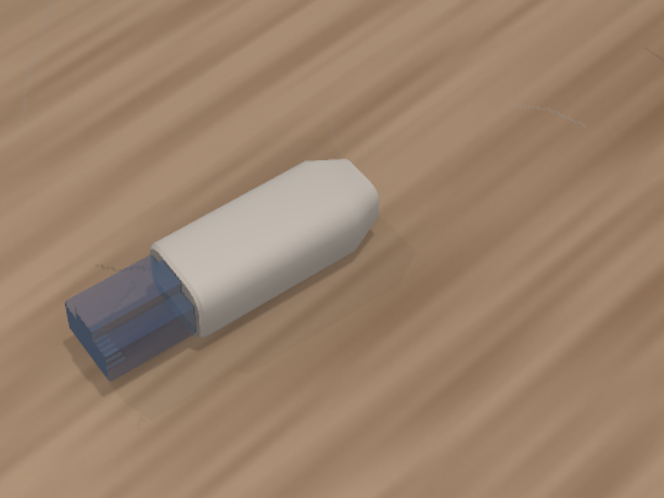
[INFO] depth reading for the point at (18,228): 239 millimeters.
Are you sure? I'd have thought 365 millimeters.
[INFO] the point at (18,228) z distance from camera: 239 millimeters.
